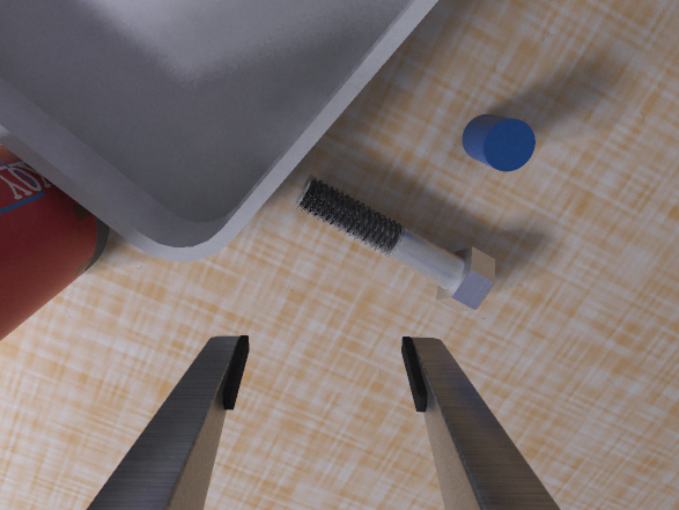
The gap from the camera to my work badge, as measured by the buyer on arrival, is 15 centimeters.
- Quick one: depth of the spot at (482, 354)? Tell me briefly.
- Around 26.5 centimeters.
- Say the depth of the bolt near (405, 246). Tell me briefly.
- That's 22.5 centimeters.
